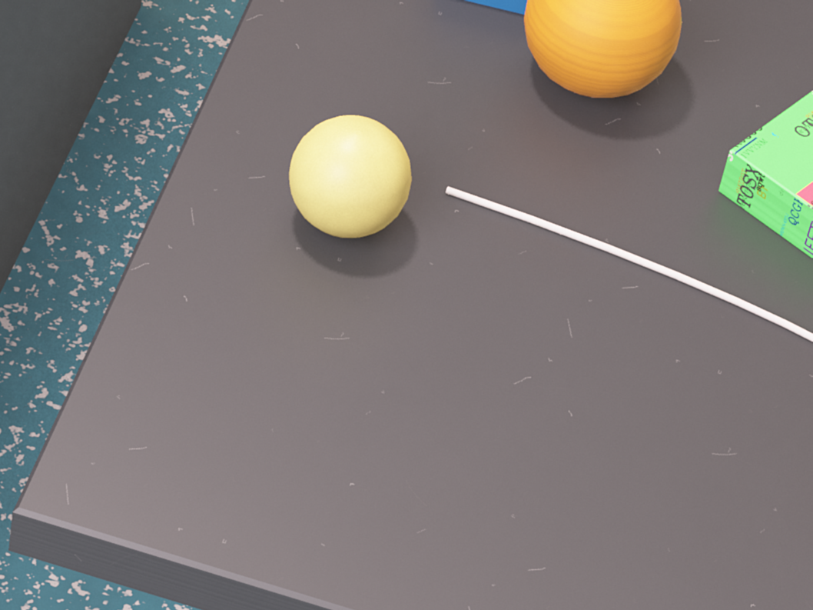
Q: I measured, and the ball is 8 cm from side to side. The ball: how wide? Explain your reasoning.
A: Actual span = 8.0 cm (as stated)
No estimate is needed, so the answer is 8.0 cm.
